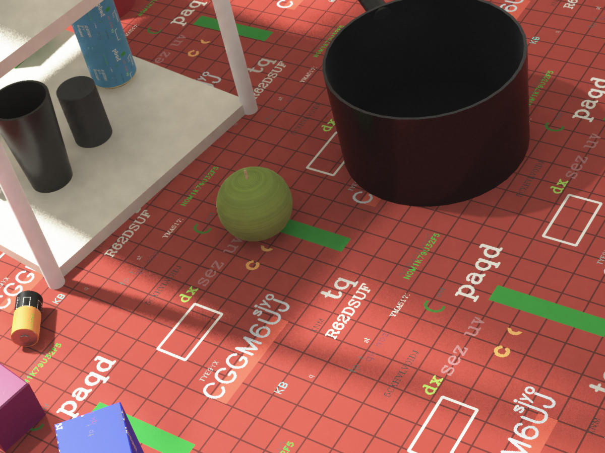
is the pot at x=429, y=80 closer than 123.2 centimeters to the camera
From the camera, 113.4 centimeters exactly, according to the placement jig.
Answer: yes
